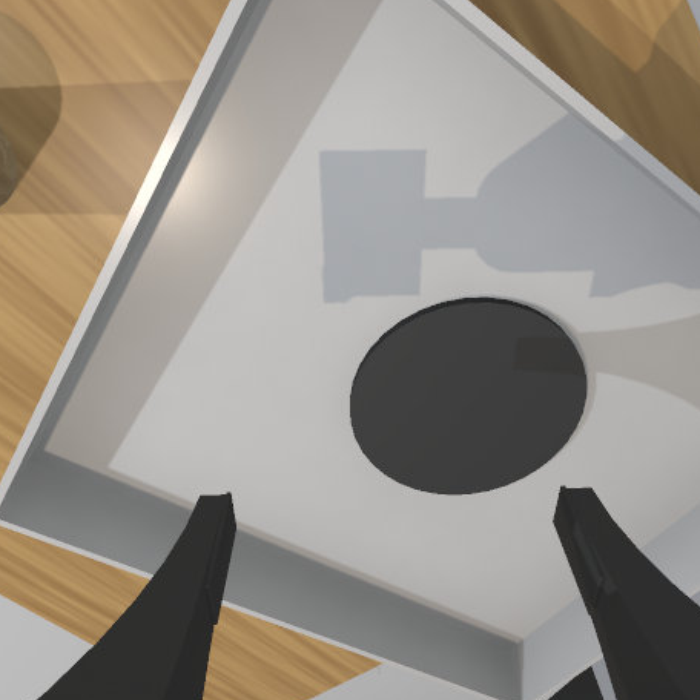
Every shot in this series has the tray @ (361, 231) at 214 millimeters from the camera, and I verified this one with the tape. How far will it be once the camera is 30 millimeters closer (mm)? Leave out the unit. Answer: 184
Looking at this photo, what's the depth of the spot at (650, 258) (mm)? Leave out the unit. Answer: 221
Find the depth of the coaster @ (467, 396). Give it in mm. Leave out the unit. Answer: 246
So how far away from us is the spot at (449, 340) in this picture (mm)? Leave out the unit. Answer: 232
